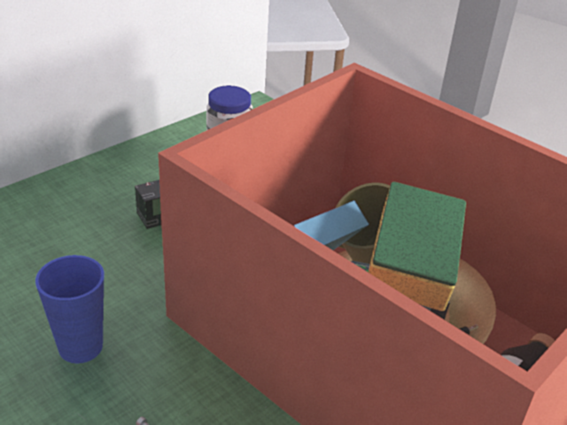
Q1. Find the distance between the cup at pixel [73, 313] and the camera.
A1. The cup at pixel [73, 313] has a depth from the camera of 73.4 centimeters.

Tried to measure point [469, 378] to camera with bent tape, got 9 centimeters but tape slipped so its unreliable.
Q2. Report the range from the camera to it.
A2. Relative to the camera, point [469, 378] sits at a depth of 54.9 centimeters.

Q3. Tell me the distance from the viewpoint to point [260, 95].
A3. Point [260, 95] has a depth from the camera of 127.5 centimeters.

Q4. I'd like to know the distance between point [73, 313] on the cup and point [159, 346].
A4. Going straight from point [73, 313] on the cup to point [159, 346] covers 11.6 centimeters.

